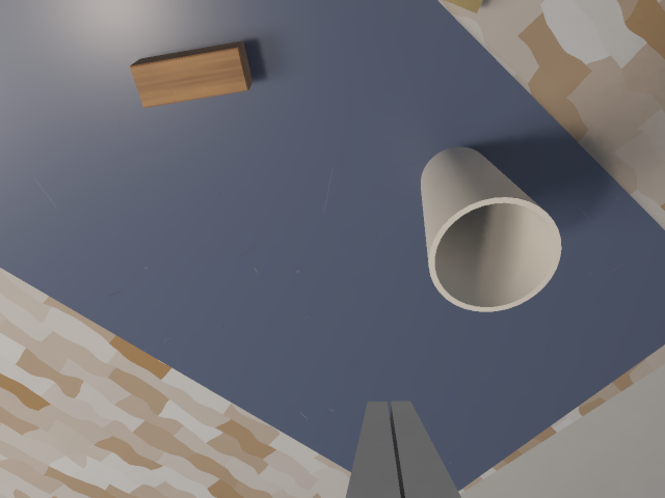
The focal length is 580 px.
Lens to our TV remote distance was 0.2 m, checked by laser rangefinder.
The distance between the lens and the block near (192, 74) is 0.322 m.
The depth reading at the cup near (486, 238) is 0.351 m.
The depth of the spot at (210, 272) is 0.409 m.
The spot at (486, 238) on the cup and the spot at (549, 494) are 1.426 m apart.
